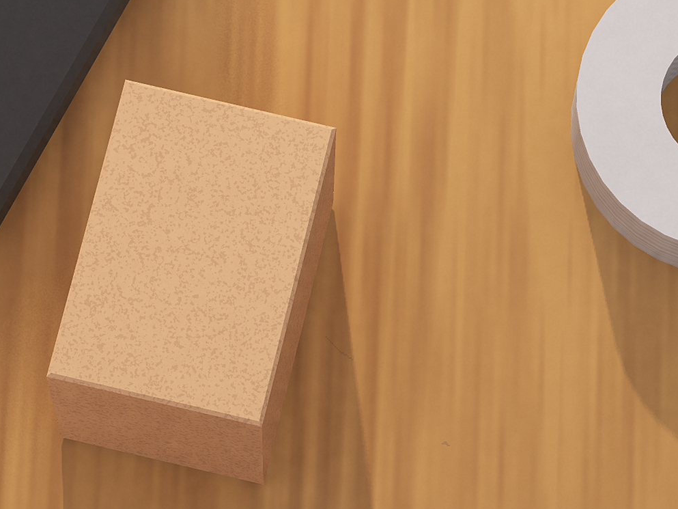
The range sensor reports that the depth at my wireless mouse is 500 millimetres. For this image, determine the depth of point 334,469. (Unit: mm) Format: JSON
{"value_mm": 849}

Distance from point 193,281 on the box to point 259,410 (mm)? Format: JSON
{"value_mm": 30}

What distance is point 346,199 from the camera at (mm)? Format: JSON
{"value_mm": 866}

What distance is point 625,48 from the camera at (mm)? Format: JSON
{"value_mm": 857}

